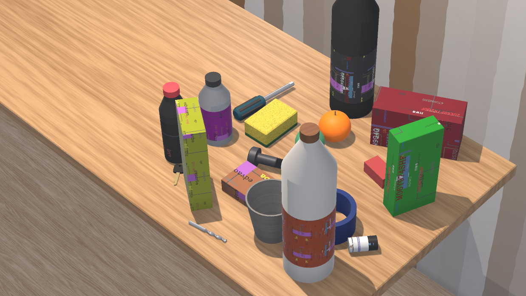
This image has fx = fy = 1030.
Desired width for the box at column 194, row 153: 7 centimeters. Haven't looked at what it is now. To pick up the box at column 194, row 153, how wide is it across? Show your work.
Depth ≈ 175.9 cm
Edge pixels: (181, 155), (207, 152)
Size in pixels = √((207 - 181)² + (155 - 152)²) = 26 px
Real size = depth · size in pixels / focal length = 175.9 · 26 / 1030 = 4.4 cm
